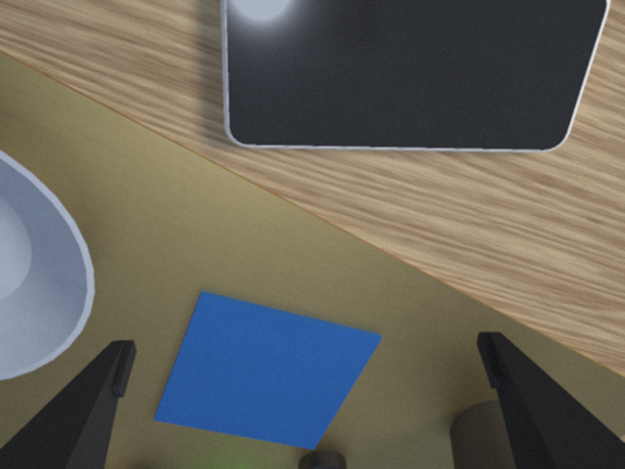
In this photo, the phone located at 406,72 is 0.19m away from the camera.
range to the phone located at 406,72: 0.19m
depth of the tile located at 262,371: 0.27m
